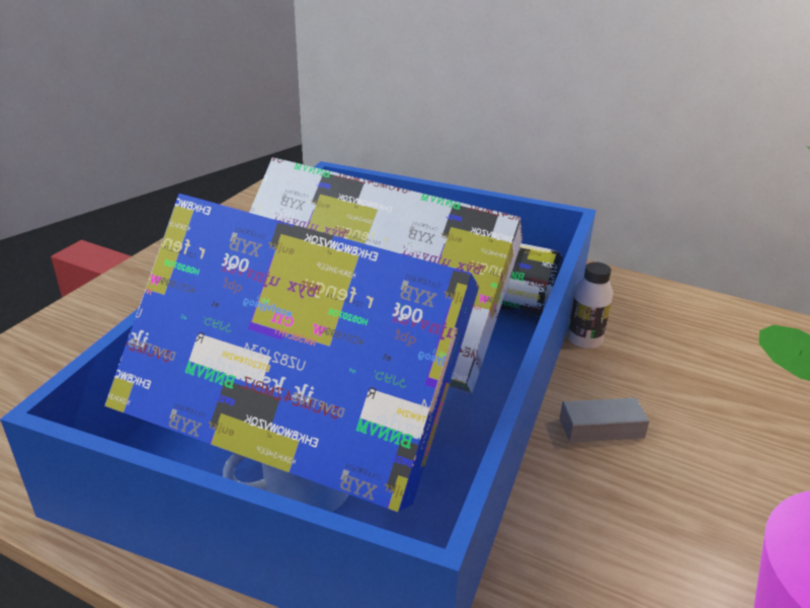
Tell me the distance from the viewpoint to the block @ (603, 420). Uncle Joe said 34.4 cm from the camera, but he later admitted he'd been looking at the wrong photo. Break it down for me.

Physical size ≈ 4.3 cm
Endpoints: (603, 399), (605, 439)
Apparent size = sqrt((605 - 603)^2 + (439 - 399)^2) = 40 px
Focal length ≈ 750 px
Depth = focal length * physical size / apparent size = 750 * 4.3 / 40 = 80.6 cm
